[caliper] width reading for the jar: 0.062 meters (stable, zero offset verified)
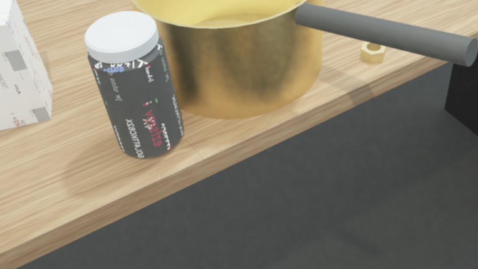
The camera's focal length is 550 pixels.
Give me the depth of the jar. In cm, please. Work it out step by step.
True size = 6.2 cm (your figure)
Edges: (101, 96), (170, 71)
Apparent size = sqrt((170 - 101)^2 + (96 - 71)^2) = 73 px
Depth = focal length * true size / apparent size = 550 * 6.2 / 73 = 46.7 cm
